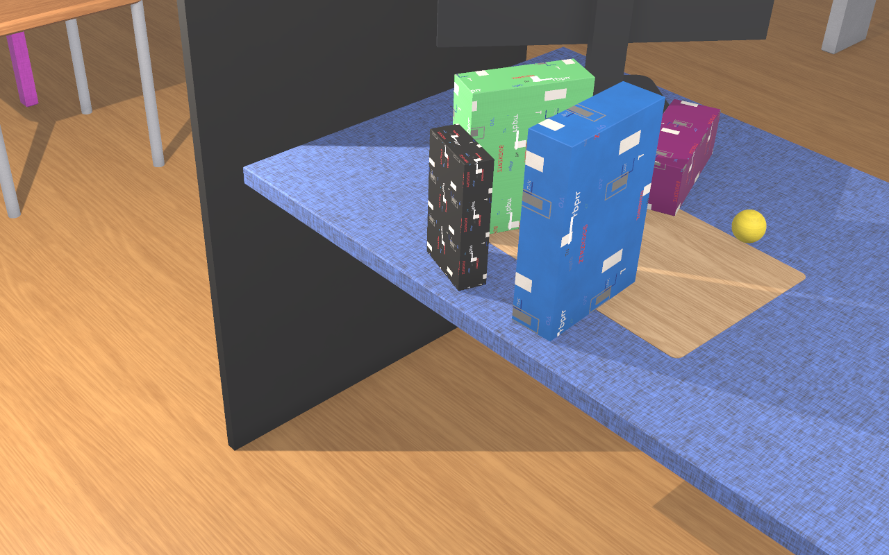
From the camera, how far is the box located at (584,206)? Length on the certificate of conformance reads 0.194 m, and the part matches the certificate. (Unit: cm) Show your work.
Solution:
Real size ≈ 19.4 cm (your figure)
Edge pixels: (560, 333), (600, 92)
Size in the image = √((600 - 560)² + (333 - 92)²) = 244 px
Focal length ≈ 1070 px
Distance from the camera = focal length · real size / size in the image = 1070 · 19.4 / 244 = 85.1 cm
